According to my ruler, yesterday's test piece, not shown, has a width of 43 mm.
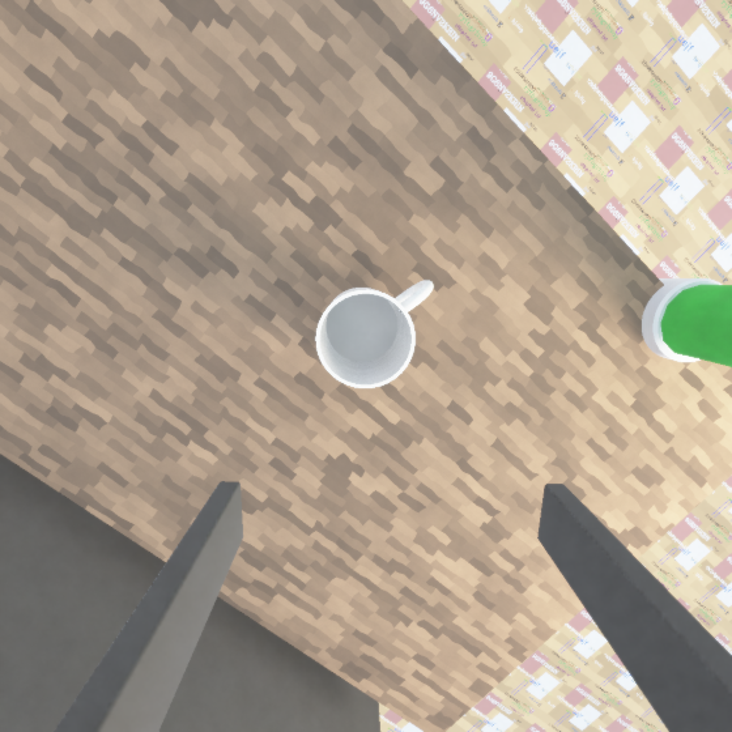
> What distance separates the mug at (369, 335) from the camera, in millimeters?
I'd say 424 mm.
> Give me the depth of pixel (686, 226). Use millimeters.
1308 mm from the camera.
